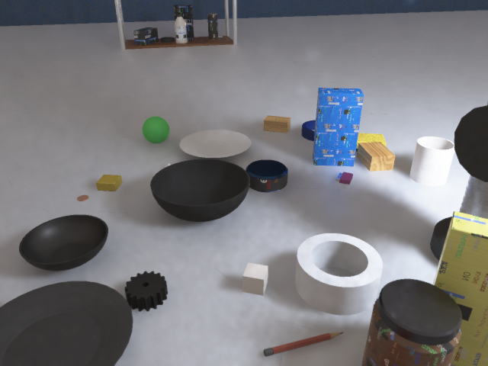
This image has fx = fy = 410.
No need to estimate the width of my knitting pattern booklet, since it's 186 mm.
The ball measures 60 mm across.
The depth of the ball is 974 mm.
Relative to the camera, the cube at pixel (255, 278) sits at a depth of 543 mm.
